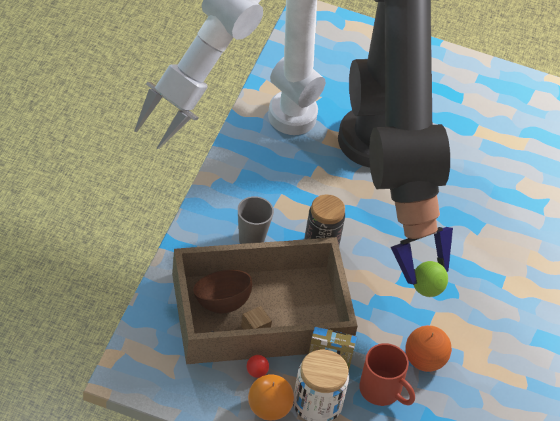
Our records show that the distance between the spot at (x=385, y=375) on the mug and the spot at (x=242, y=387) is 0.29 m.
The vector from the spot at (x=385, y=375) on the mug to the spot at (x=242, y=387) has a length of 0.29 m.
